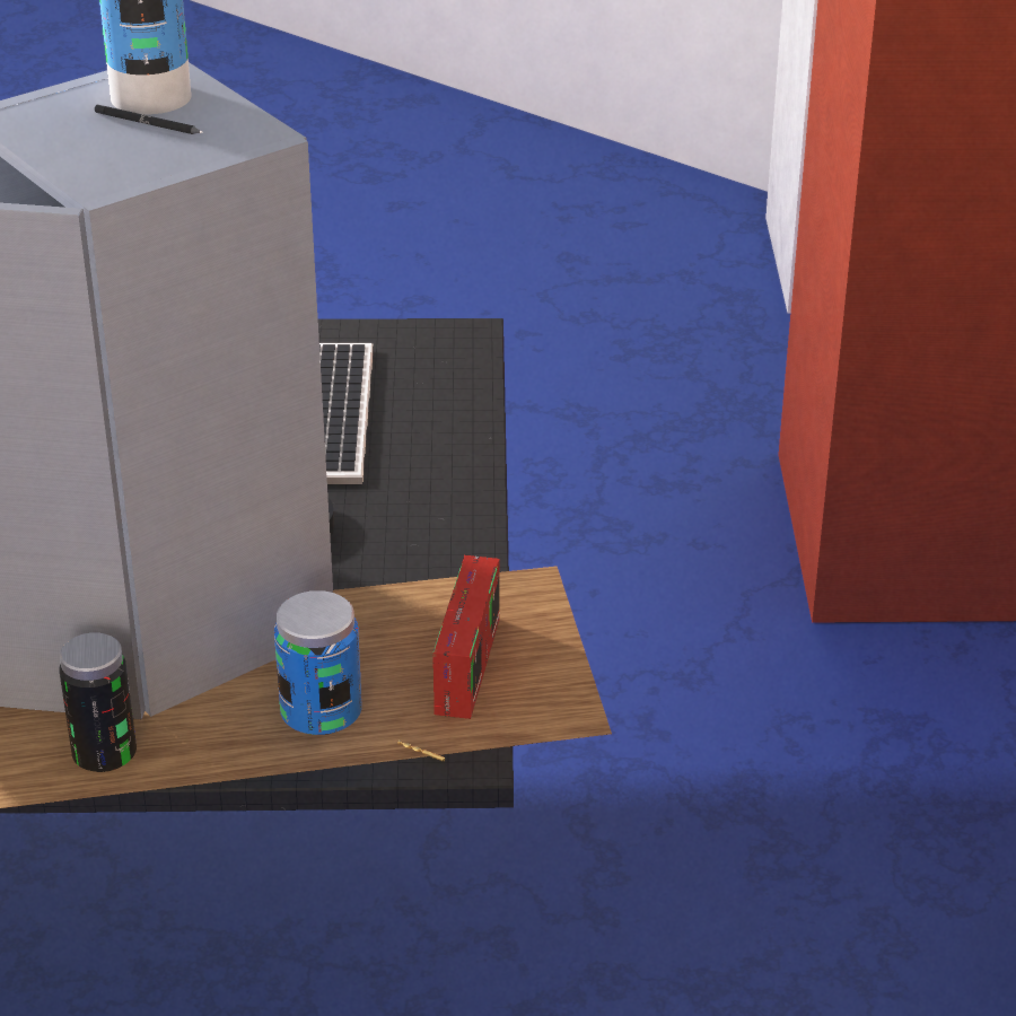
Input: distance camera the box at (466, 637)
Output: Around 224 cm
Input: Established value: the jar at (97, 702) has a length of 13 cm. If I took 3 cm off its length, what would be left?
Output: 10 cm
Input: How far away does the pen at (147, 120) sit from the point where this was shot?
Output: Around 189 cm
